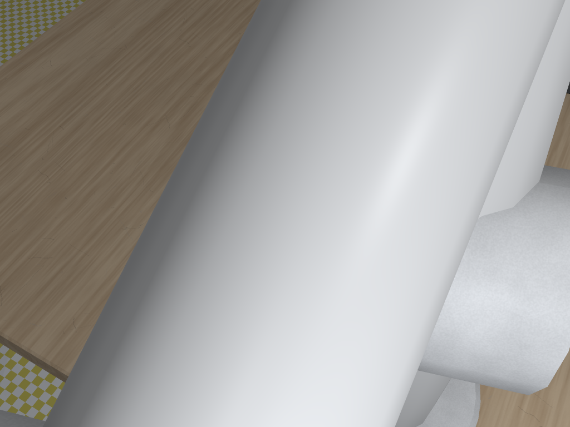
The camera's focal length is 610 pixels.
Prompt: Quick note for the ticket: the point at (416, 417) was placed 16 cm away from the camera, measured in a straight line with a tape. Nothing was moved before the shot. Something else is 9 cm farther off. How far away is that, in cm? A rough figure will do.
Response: 25 cm

